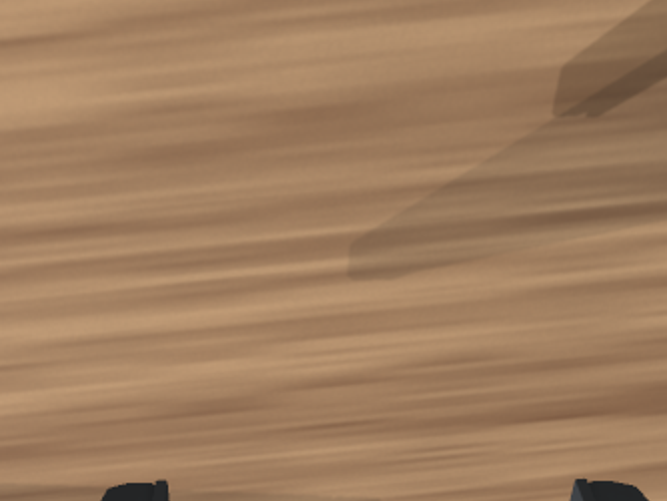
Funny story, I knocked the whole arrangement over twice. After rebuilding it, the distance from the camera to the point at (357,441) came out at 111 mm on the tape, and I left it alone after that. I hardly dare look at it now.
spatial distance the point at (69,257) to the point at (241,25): 33 mm
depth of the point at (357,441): 111 mm
